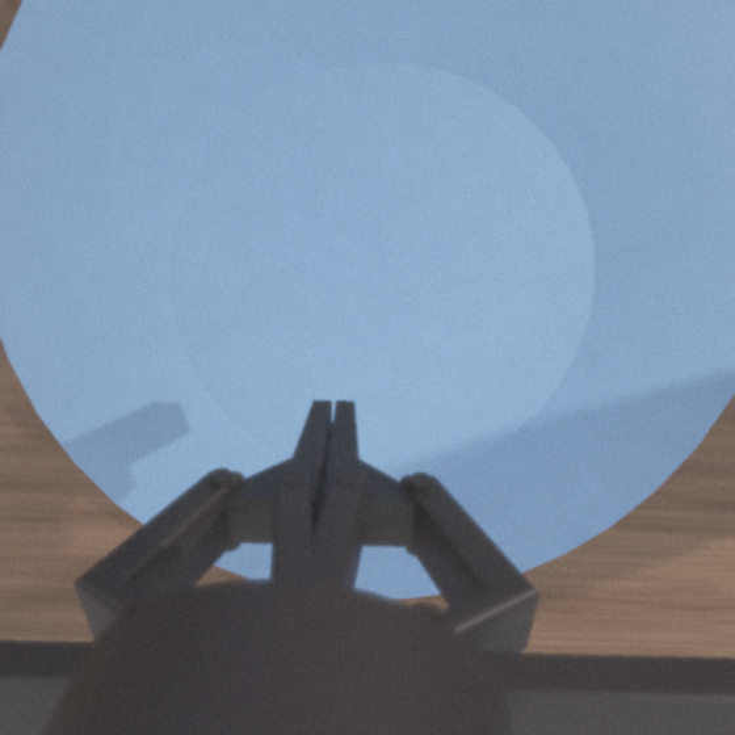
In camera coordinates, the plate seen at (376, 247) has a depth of 16.9 cm.
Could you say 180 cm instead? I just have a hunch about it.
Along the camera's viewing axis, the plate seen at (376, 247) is 16.9 cm out.
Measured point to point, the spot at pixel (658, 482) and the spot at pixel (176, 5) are 22.5 cm apart.
